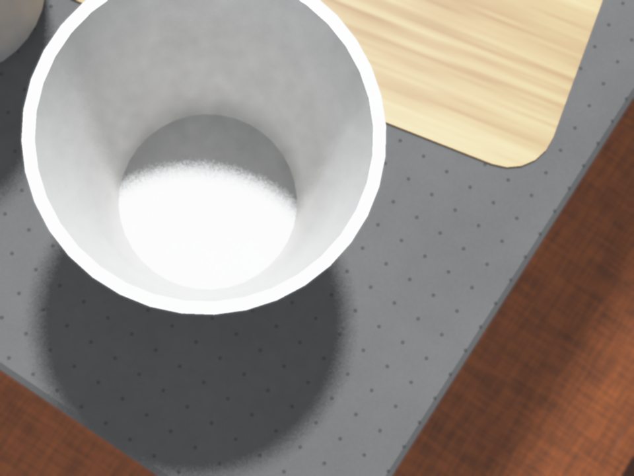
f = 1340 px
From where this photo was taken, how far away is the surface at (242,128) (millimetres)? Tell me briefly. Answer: Measured from the camera, the surface at (242,128) is 424mm away.
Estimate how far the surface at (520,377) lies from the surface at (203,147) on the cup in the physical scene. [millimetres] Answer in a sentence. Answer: Measured point to point, the surface at (203,147) on the cup and the surface at (520,377) are 933mm apart.
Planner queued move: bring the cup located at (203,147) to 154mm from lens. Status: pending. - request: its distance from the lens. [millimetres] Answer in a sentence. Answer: The distance from the camera to the cup located at (203,147) is 422mm.
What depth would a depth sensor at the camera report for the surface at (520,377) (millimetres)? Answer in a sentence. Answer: The camera sees the surface at (520,377) at a depth of 1310mm.
